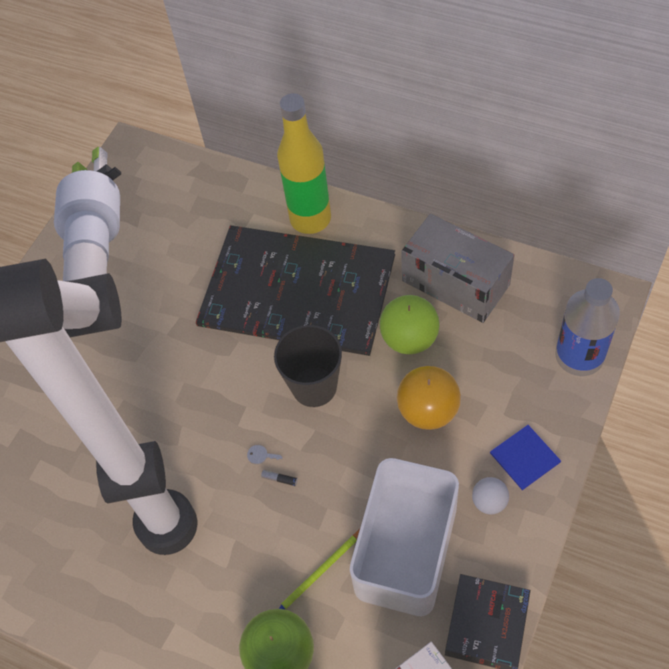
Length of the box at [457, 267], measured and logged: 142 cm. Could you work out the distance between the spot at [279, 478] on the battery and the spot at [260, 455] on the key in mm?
around 42 mm
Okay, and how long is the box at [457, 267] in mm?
I think there's been a mix-up: it looks like 142 mm, not 142 cm.
